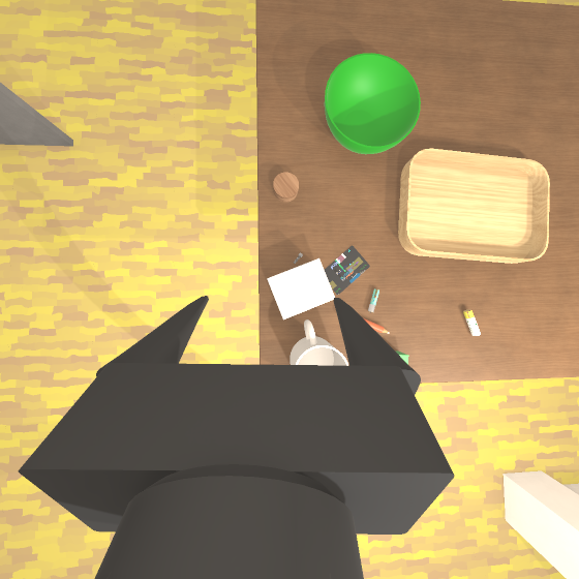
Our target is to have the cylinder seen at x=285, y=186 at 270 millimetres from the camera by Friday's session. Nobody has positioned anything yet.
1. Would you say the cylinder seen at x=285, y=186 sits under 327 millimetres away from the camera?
No
